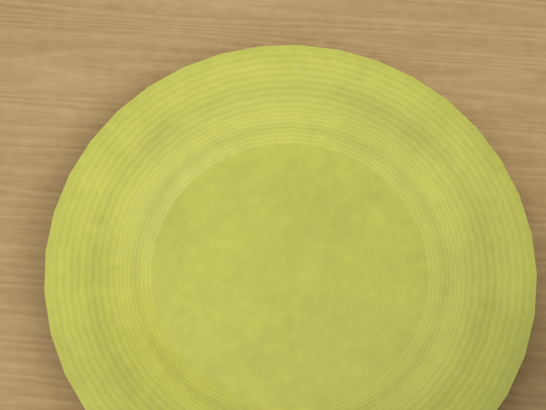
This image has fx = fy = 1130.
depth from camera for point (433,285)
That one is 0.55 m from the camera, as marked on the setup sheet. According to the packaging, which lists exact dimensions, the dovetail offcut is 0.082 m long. 0.55 m
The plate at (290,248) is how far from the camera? 0.557 m
